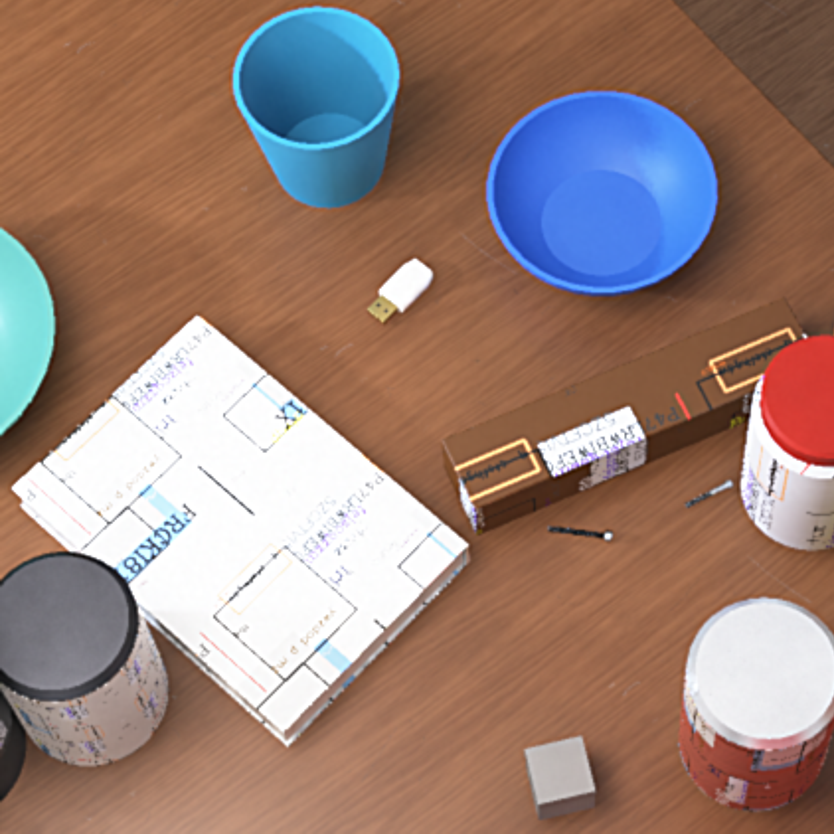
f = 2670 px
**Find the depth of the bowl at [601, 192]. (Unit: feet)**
4.8 ft

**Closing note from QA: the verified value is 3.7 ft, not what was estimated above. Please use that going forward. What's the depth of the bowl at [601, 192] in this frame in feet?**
3.7 ft

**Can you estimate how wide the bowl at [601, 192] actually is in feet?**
0.3 ft

